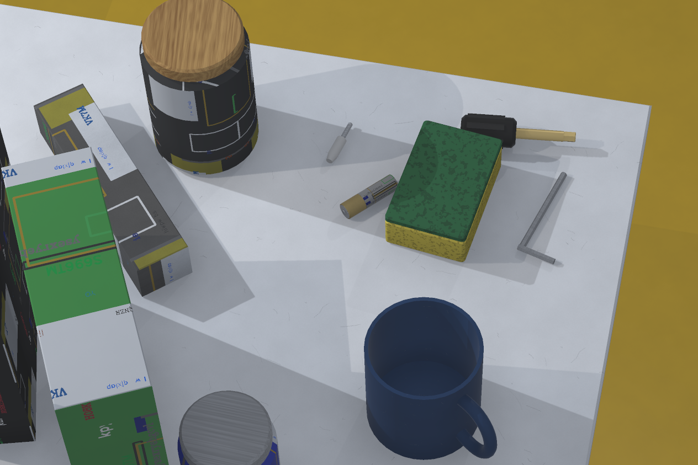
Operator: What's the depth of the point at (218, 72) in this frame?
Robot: Maybe 5.2ft.
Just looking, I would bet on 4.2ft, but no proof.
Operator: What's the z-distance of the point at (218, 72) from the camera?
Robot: It's about 5.2ft away.
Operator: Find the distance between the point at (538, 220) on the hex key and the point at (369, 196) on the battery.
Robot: Around 0.5ft.
